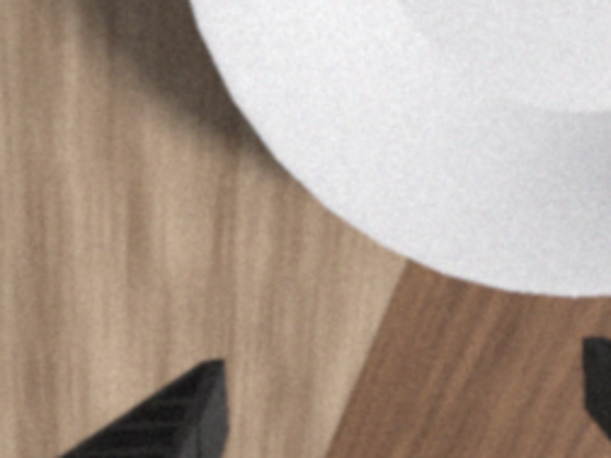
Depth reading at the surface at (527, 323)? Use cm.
The depth of the surface at (527, 323) is 24.1 cm.
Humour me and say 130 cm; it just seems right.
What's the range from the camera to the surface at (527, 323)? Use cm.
The camera sees the surface at (527, 323) at a depth of 24.1 cm.
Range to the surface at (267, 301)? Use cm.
The camera sees the surface at (267, 301) at a depth of 23.9 cm.
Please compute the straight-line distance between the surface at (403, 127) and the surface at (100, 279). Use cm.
A string stretched from the surface at (403, 127) to the surface at (100, 279) would measure 9.6 cm.
